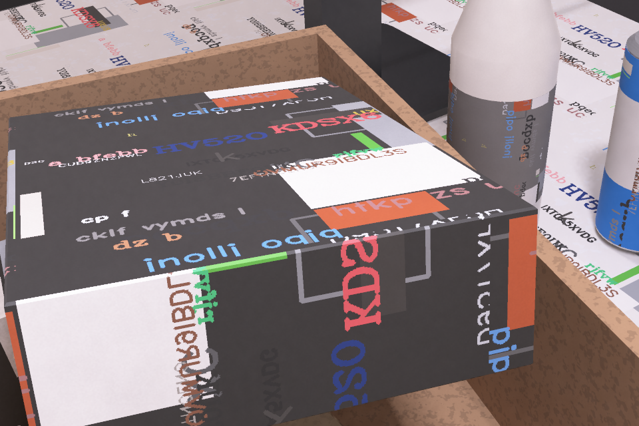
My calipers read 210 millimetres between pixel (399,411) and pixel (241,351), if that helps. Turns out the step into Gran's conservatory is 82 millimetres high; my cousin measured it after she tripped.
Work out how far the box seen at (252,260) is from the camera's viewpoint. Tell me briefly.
252 millimetres.
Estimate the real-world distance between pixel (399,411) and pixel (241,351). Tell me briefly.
210 millimetres, as you mentioned.
